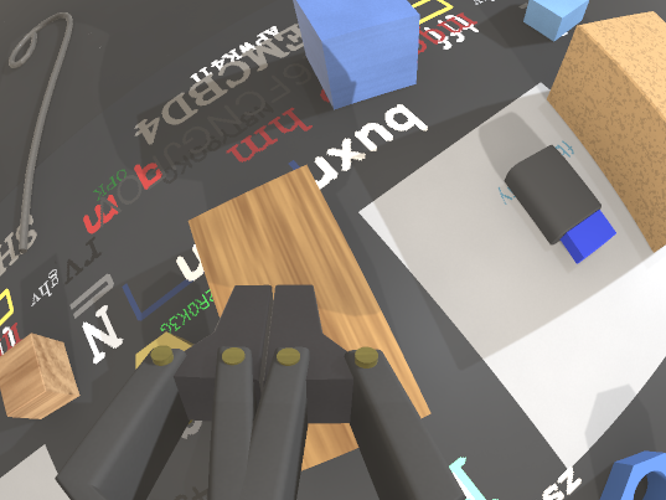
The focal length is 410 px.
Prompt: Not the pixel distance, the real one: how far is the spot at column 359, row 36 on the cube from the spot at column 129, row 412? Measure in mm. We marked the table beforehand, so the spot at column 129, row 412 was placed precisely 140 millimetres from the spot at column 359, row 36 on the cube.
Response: 140

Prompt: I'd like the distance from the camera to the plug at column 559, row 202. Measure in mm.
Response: 131

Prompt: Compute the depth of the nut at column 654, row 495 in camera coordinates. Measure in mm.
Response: 95

